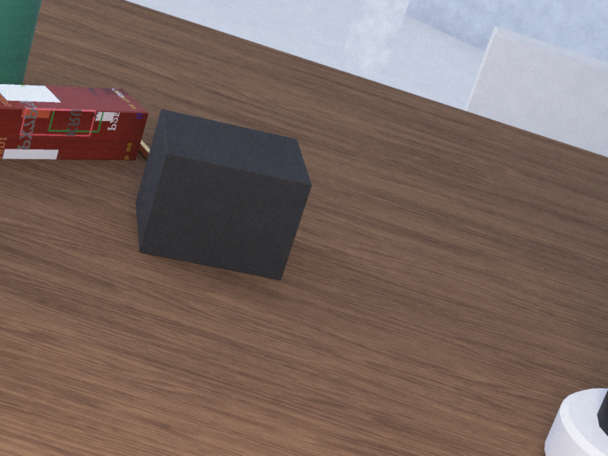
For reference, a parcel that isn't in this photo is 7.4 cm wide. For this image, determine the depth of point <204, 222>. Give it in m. 1.017 m.
